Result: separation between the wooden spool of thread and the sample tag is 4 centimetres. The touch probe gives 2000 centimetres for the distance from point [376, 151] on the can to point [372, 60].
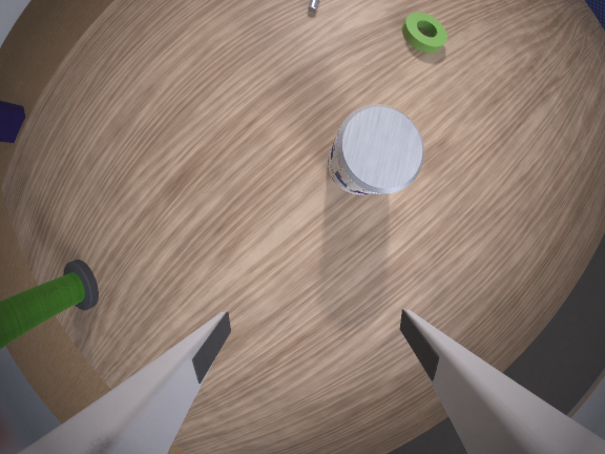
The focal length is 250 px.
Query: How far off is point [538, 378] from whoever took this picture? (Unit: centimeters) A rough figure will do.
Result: around 24 centimetres
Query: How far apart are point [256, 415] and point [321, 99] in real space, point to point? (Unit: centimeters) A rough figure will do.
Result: around 49 centimetres
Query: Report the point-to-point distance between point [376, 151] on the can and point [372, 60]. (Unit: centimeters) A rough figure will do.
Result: It looks closer to 19 centimetres, so I'd double-check that 2000 centimetres.
